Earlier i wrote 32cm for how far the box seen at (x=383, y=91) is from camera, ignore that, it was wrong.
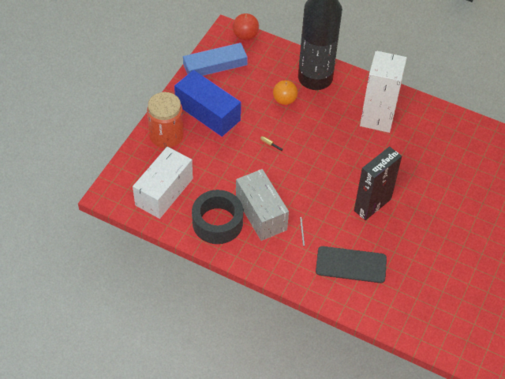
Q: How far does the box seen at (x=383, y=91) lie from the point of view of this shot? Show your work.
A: Actual size ≈ 7.1 cm
Endpoints: (367, 88), (397, 94)
Size in pixels = √((397 − 367)² + (94 − 88)²) = 31 px
Focal length ≈ 960 px
Depth = focal length × actual size / size in pixels = 960 × 7.1 / 31 = 219.9 cm
